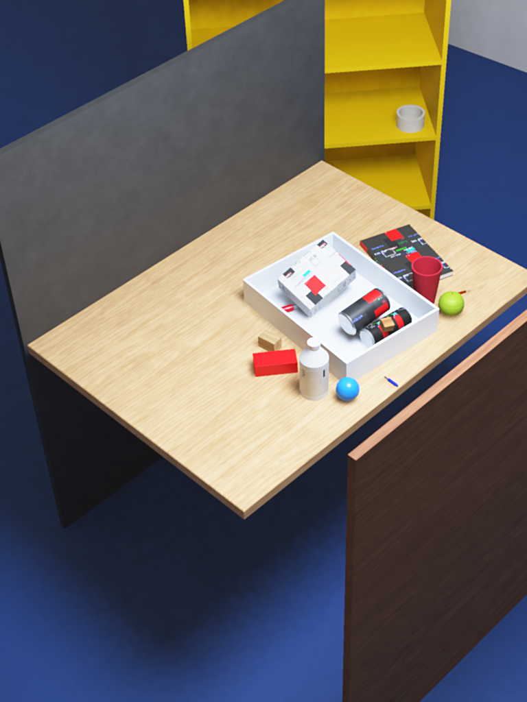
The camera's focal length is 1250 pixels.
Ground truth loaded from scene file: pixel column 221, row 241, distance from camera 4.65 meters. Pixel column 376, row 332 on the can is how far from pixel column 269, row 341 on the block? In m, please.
0.36 meters.
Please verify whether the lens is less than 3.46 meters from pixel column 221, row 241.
No.
